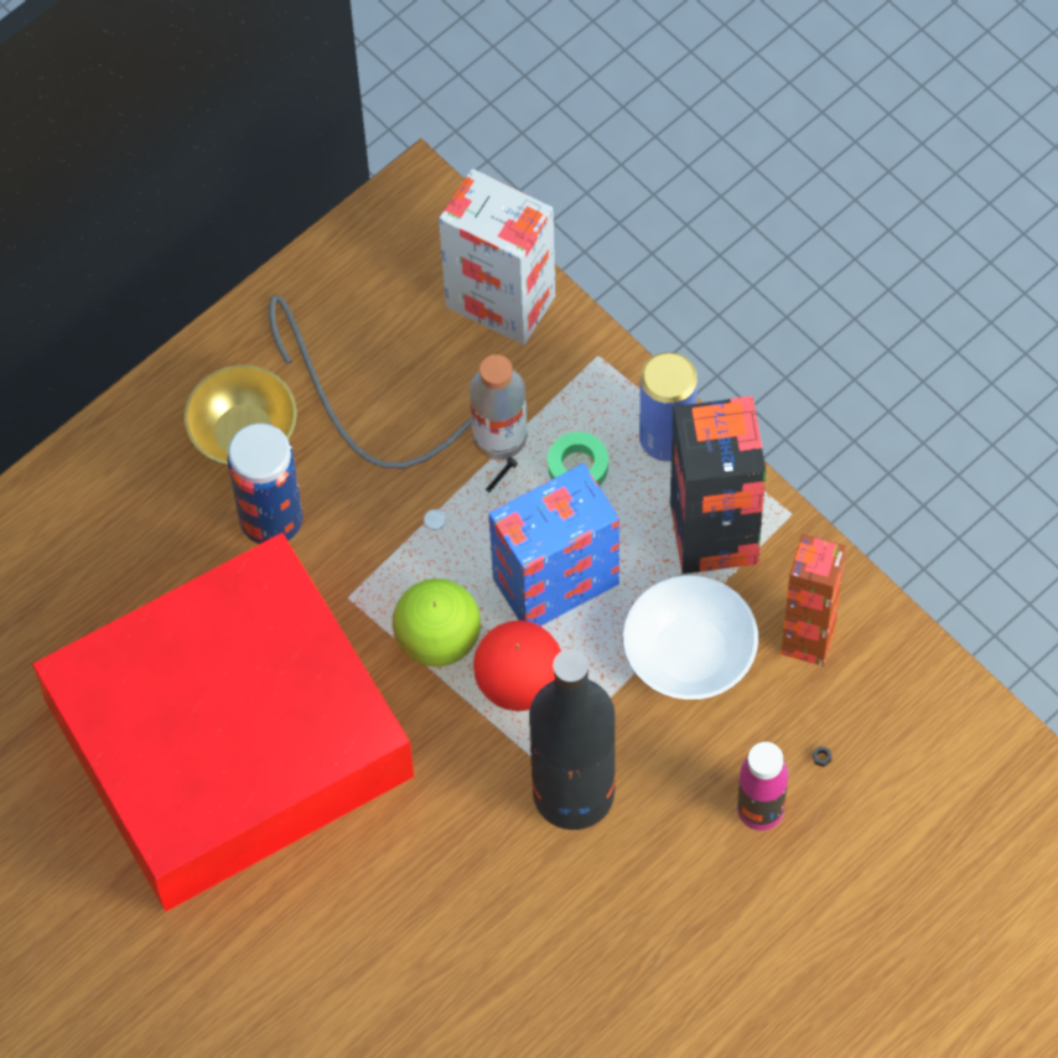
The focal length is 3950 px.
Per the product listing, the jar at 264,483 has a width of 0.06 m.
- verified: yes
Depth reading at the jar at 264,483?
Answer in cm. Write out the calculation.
Real size ≈ 6.0 cm, as given
Edges: (233, 488), (296, 478)
Size in the image = √((296 - 233)² + (488 - 478)²) = 64 px
Depth = focal length × real size / size in the image = 3950 × 6.0 / 64 = 370.3 cm
